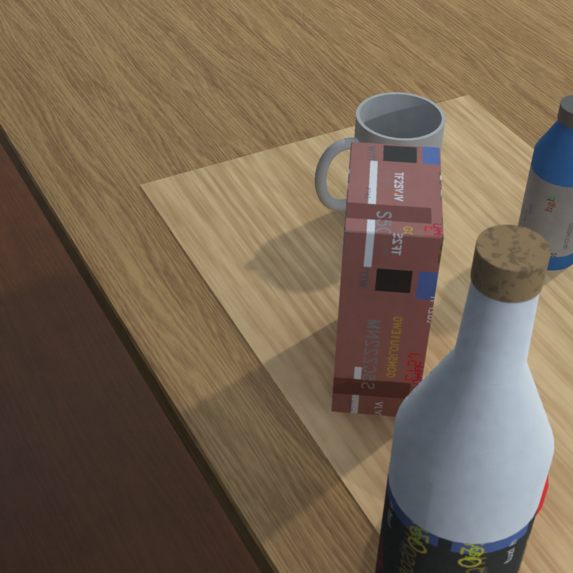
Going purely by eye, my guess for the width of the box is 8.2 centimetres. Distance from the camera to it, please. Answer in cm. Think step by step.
Actual size ≈ 6.1 cm
Edges: (341, 276), (436, 283)
Size in the image = √((436 - 341)² + (283 - 276)²) = 95 px
Focal length ≈ 1030 px
Depth = focal length · actual size / size in the image = 1030 · 6.1 / 95 = 66.1 cm
